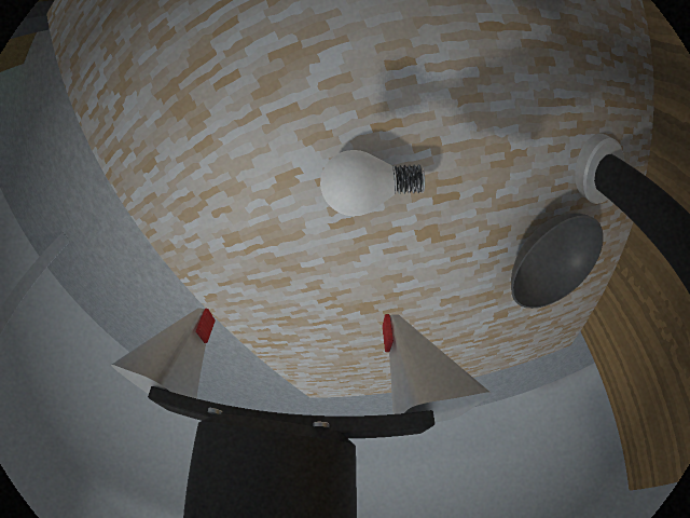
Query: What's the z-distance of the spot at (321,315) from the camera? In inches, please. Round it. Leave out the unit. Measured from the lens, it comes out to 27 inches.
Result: 27
